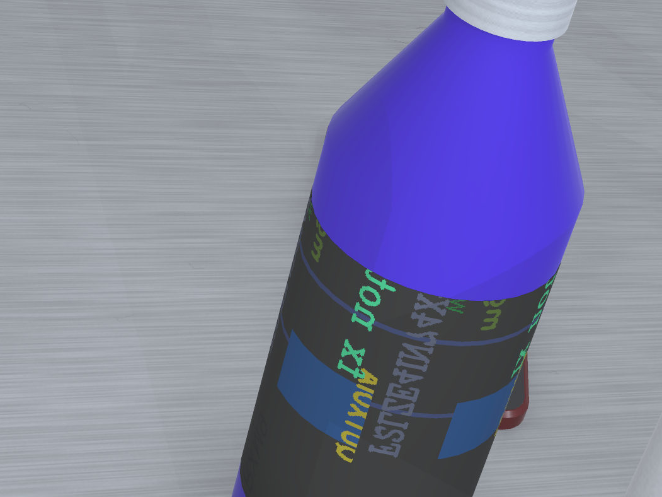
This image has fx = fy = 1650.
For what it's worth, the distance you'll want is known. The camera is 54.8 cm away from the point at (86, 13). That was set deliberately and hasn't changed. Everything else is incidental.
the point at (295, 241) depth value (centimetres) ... 46.9
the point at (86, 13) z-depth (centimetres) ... 54.8
